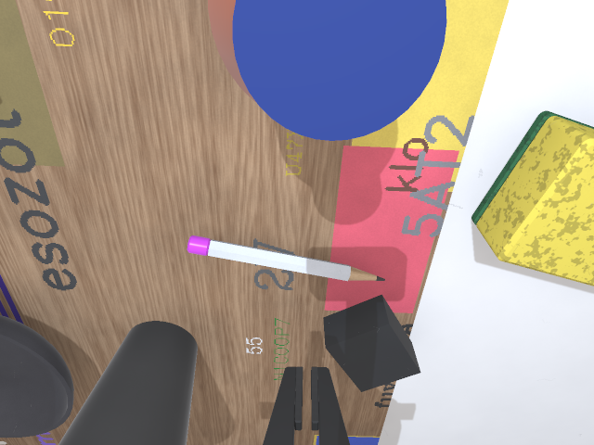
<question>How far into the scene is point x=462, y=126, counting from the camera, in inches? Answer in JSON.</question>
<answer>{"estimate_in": 7.2}</answer>
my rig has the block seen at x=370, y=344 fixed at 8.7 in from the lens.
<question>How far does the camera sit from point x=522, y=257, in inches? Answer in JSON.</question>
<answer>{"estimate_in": 6.8}</answer>
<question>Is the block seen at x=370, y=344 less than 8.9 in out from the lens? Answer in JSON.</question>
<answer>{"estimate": true}</answer>
